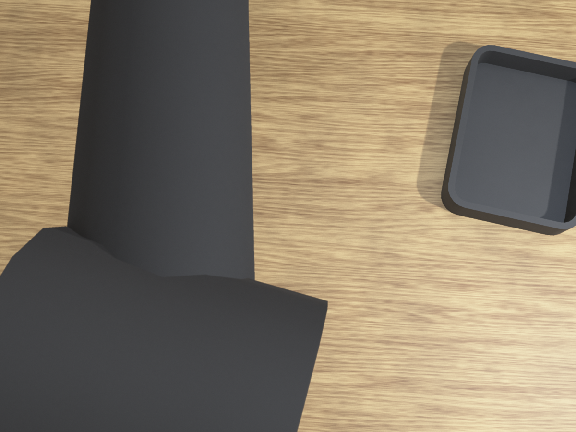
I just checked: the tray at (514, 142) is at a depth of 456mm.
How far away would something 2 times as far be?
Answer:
912mm
